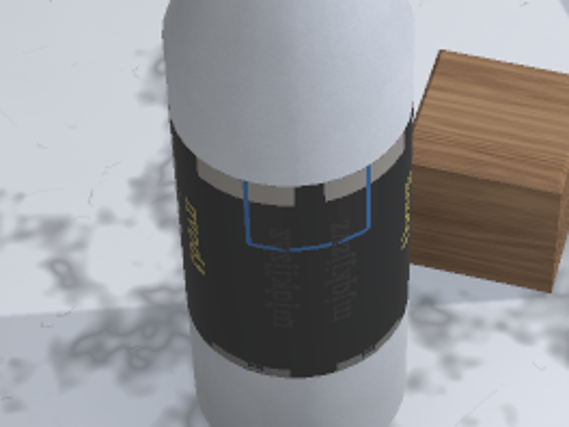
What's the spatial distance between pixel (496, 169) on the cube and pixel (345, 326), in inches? 3.1
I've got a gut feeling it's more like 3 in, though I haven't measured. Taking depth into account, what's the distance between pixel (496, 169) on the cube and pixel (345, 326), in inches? 3.1
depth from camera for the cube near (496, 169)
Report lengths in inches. 23.6
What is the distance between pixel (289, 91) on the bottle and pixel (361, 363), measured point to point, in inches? 4.2
